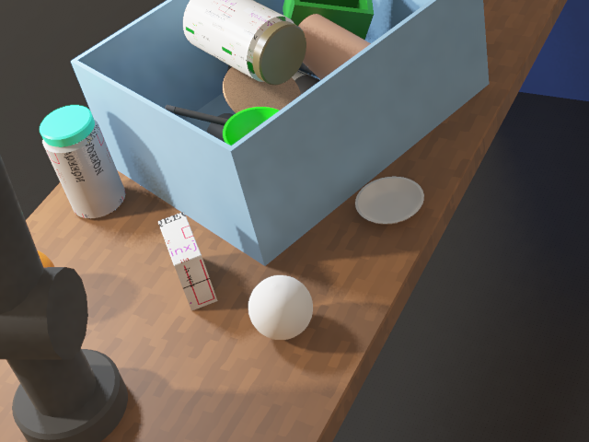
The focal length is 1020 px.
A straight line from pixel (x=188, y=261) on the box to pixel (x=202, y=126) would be 33.1cm long.
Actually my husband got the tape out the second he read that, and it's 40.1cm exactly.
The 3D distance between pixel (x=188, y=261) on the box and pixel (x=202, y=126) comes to 40.1cm.
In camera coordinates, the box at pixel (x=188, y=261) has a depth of 129.7cm.
